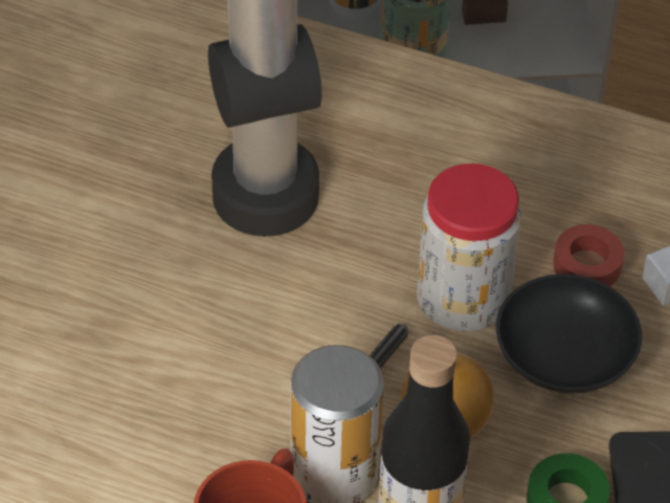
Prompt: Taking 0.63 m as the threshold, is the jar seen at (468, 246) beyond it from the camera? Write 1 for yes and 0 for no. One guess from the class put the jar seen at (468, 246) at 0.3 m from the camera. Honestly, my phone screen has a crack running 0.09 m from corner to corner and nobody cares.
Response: 1

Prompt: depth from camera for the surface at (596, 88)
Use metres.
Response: 2.77

